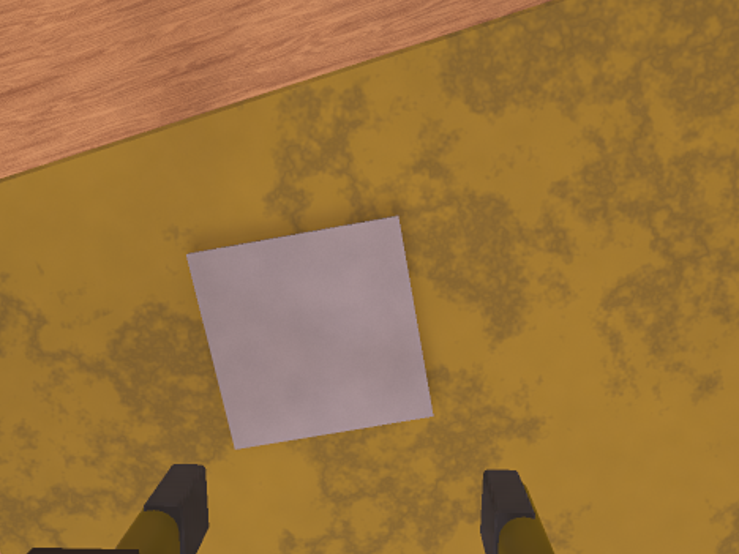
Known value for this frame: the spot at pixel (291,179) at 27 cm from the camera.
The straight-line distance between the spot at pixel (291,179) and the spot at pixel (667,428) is 23 cm.
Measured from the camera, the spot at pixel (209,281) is 28 cm away.
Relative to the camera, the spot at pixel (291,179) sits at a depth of 27 cm.
